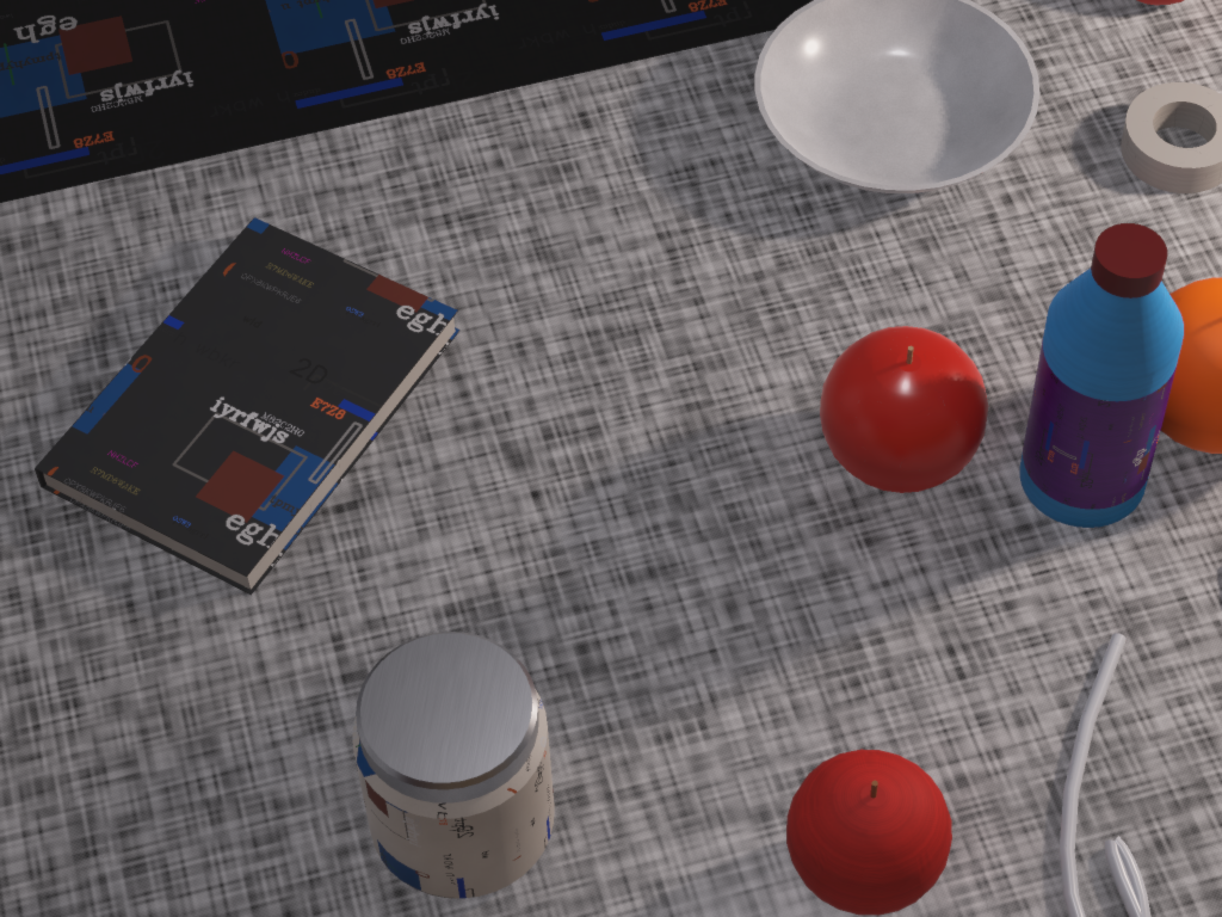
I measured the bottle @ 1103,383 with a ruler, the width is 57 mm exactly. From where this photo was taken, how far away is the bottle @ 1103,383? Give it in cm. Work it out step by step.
Physical span ≈ 5.7 cm, as given
Edges: (1040, 358), (1169, 391)
Apparent span = √((1169 − 1040)² + (391 − 358)²) = 133 px
Focal length ≈ 2610 px
Distance = focal length × physical span ÷ apparent span = 2610 × 5.7 ÷ 133 = 111.9 cm
